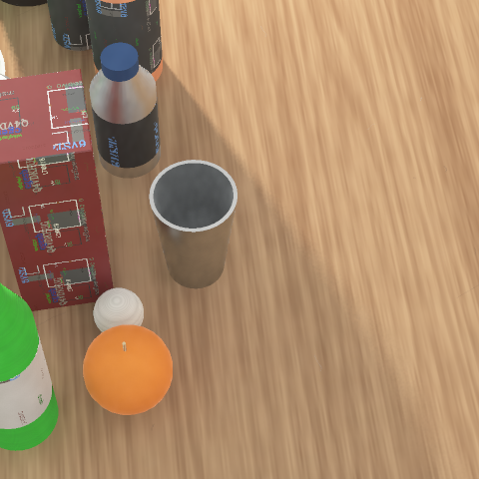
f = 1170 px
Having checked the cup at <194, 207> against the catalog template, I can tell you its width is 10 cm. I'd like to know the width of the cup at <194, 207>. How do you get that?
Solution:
True span = 10.0 cm (your figure)
No estimate is needed, so the answer is 10.0 cm.
